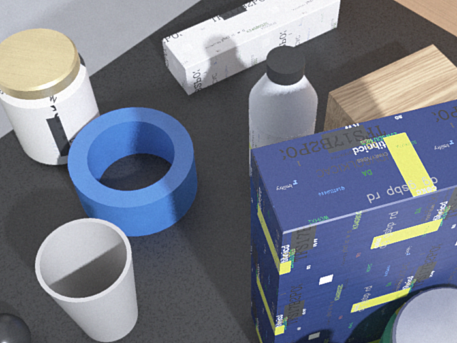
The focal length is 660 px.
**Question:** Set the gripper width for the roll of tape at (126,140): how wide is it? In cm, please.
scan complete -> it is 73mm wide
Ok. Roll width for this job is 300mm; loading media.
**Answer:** 7.3 cm.

